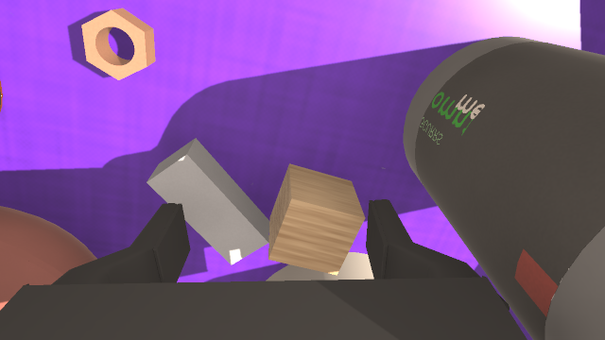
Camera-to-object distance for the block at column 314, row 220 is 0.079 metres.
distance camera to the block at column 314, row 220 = 0.079 metres.
